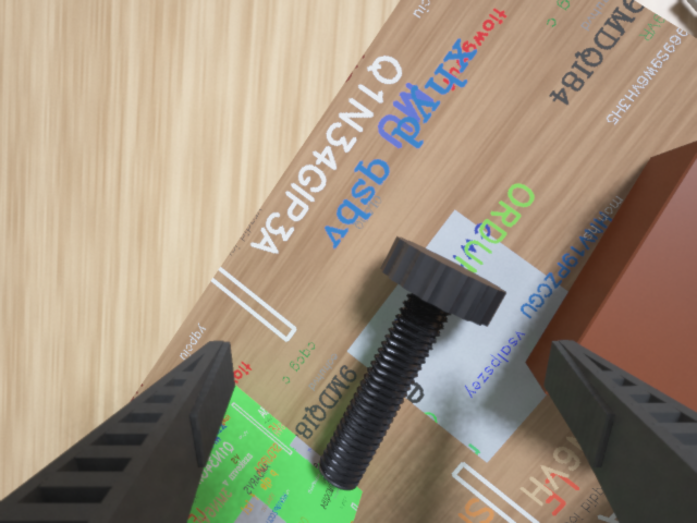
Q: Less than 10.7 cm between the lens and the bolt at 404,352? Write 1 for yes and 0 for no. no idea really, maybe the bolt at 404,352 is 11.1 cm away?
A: 0
